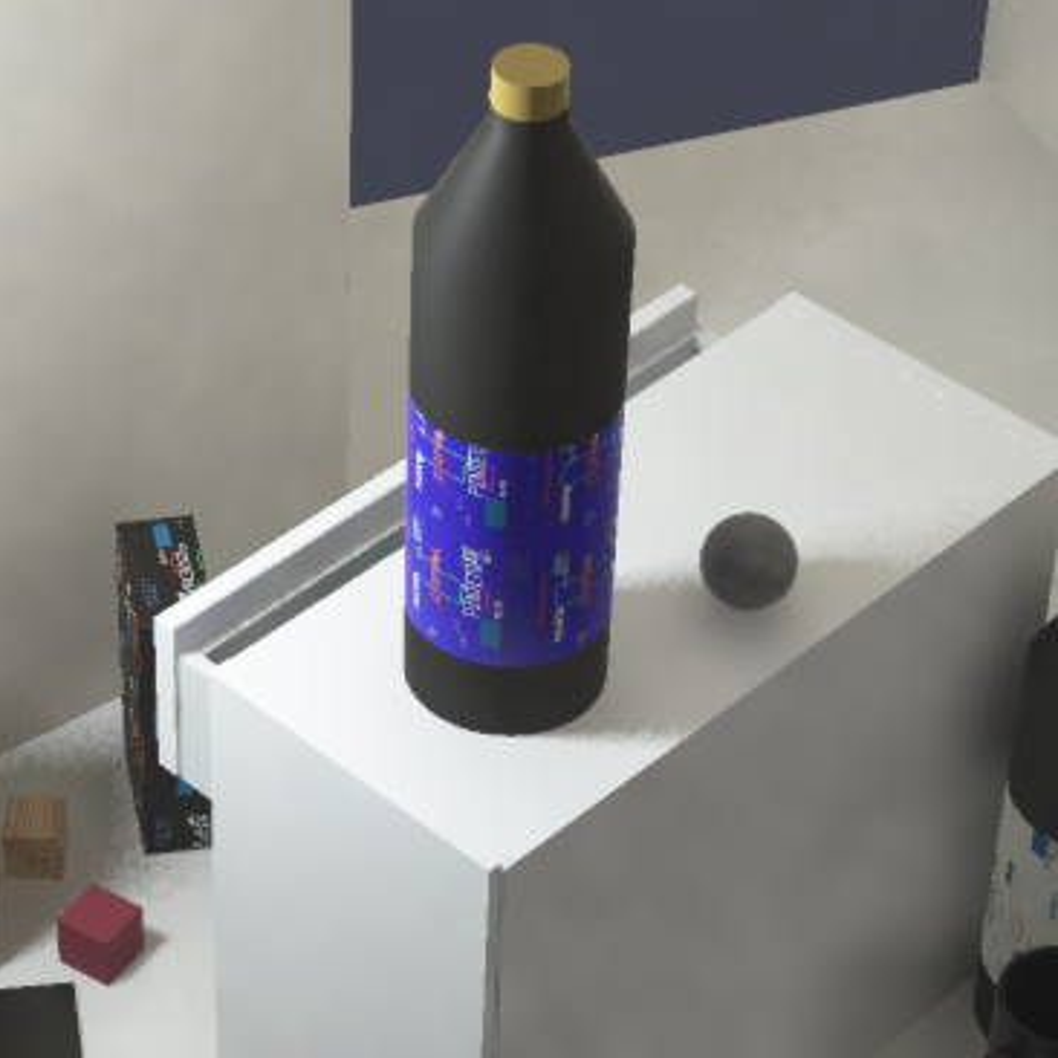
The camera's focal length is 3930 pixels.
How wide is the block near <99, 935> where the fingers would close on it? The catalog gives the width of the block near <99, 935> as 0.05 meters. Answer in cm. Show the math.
Physical span ≈ 5.0 cm (given)
There's nothing to calculate: the width is 5.0 cm.
